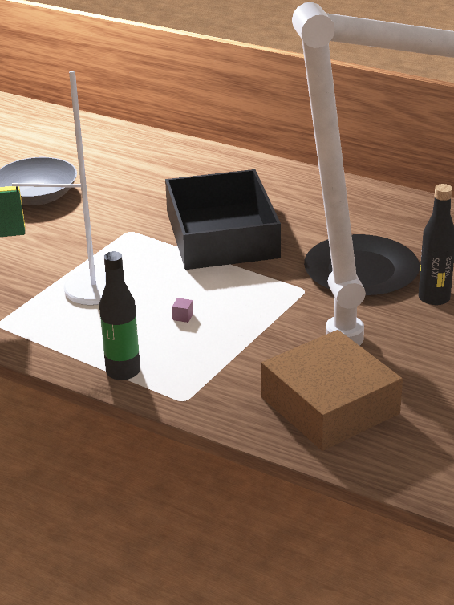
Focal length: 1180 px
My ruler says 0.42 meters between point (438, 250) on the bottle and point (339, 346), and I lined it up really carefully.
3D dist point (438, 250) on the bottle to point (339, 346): 0.42 meters
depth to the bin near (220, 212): 3.49 meters
